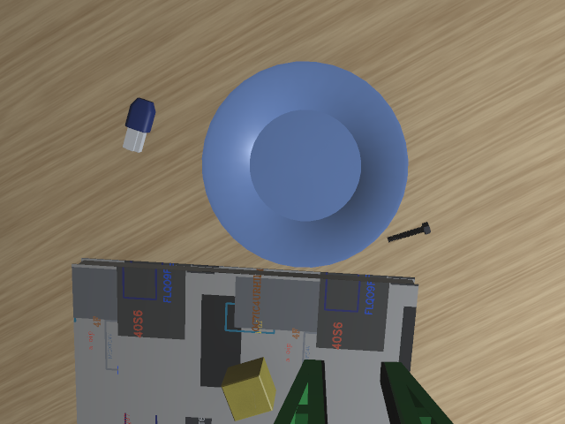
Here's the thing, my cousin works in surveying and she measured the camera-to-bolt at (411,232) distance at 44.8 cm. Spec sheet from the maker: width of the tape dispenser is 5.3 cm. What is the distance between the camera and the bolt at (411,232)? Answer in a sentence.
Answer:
That's given as 44.8 cm.
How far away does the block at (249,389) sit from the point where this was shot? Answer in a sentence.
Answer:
The depth is 43.6 cm.
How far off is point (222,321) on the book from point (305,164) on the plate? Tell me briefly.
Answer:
Straight line: 15.4 cm.
